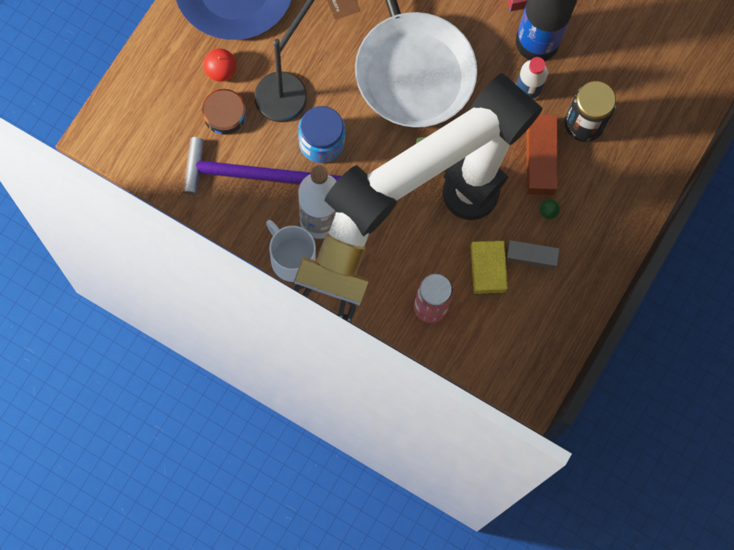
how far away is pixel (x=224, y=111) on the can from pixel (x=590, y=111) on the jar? 71 cm.
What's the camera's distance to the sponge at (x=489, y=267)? 294 cm.
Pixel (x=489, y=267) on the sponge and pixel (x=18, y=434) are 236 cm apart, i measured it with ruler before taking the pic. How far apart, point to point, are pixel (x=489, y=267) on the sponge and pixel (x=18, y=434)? 236 cm.
